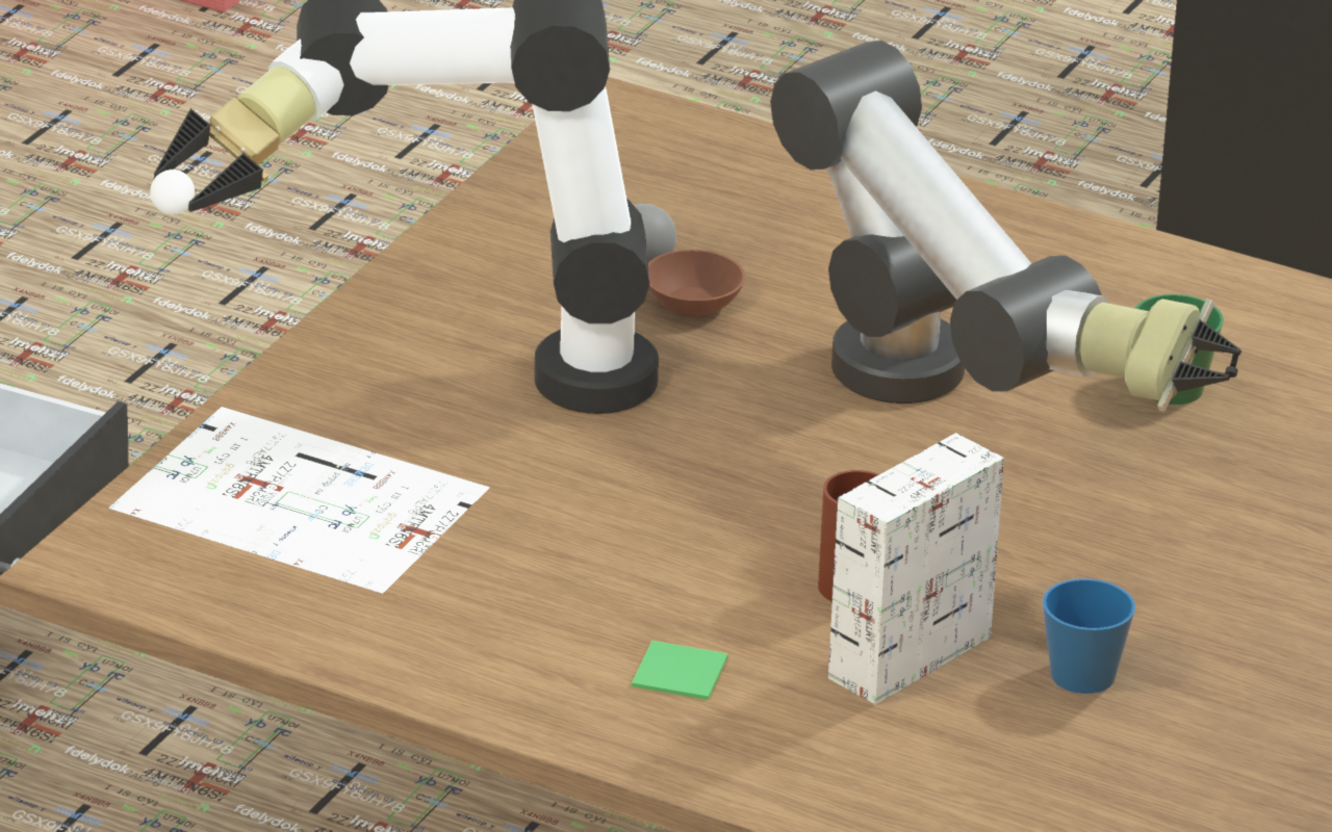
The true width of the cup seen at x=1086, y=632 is 0.07 m.
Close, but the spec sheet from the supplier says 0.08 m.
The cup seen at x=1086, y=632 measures 0.08 m across.
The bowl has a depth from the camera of 6.34 m.
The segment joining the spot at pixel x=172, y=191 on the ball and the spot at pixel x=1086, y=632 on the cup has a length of 1.11 m.
